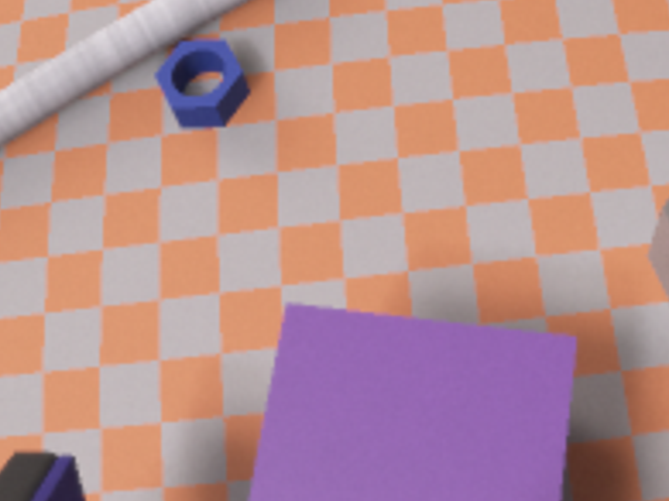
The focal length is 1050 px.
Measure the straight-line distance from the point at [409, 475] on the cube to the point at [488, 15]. 3.5 inches
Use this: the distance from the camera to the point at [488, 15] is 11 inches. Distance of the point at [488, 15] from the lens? 11 inches
